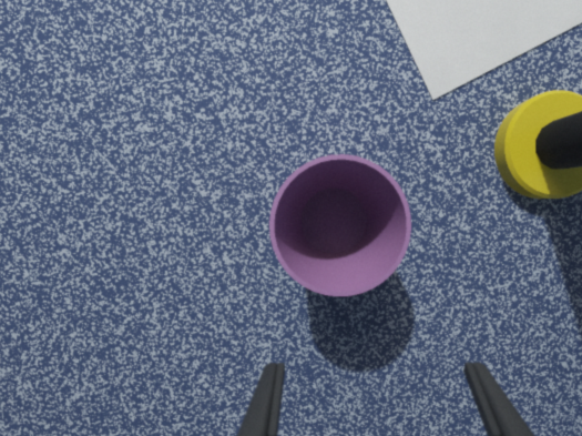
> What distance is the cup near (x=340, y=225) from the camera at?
around 13.2 inches
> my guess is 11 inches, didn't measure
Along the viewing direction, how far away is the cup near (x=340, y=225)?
around 13.2 inches
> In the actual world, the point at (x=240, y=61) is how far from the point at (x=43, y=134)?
around 7.1 inches
